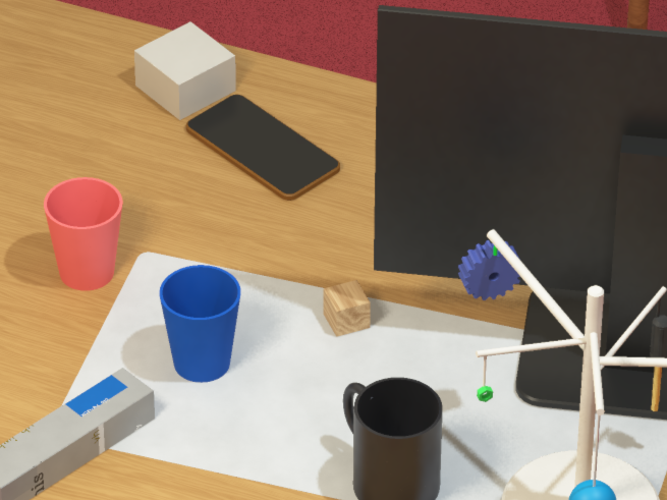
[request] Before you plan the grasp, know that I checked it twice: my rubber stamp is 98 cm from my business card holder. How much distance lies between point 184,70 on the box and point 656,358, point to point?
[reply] Approx. 77 cm.
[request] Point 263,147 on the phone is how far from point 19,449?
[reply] Approx. 52 cm.
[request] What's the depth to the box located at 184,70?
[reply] Approx. 396 cm.
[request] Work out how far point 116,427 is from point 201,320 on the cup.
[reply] Approx. 13 cm.
